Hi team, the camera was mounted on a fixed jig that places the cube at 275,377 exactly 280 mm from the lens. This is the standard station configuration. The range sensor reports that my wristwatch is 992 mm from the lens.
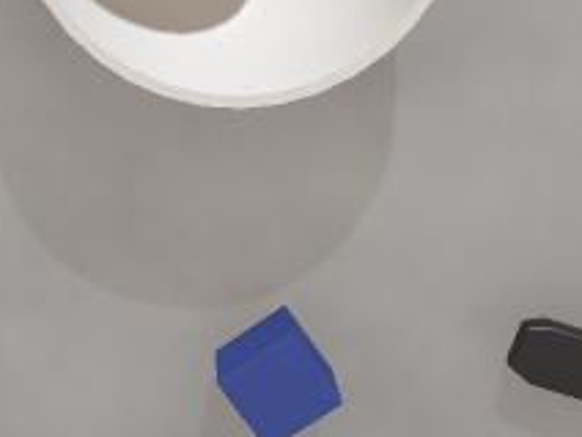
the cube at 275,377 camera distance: 280 mm
